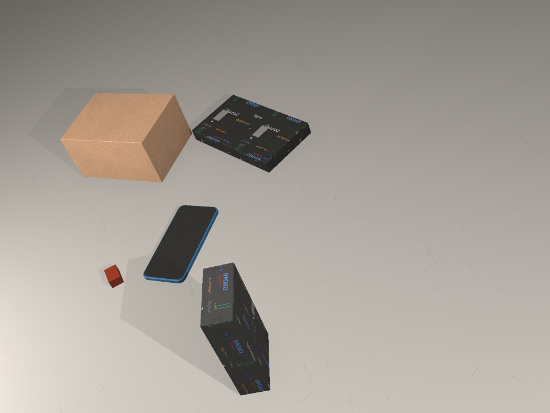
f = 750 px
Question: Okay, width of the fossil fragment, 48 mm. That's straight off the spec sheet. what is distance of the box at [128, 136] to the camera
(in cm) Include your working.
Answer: Real span ≈ 15.8 cm
Edges: (125, 178), (127, 93)
Apparent span = √((127 - 125)² + (178 - 93)²) = 85 px
Distance from the camera = focal length · real span / apparent span = 750 · 15.8 / 85 = 139.4 cm
